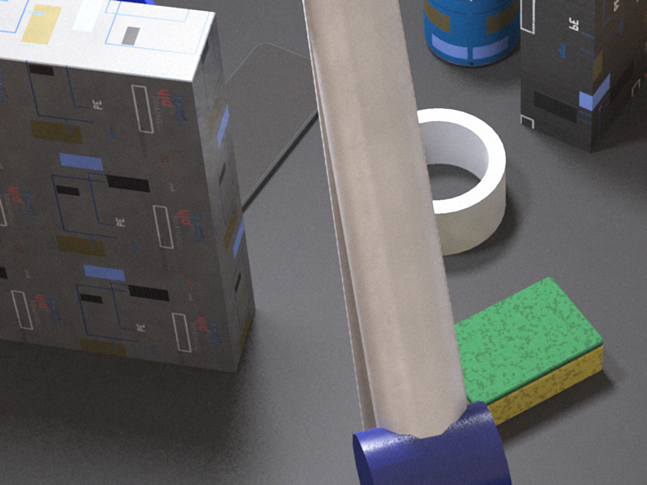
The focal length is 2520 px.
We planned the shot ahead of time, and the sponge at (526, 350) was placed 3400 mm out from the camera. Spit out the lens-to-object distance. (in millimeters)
3400 mm
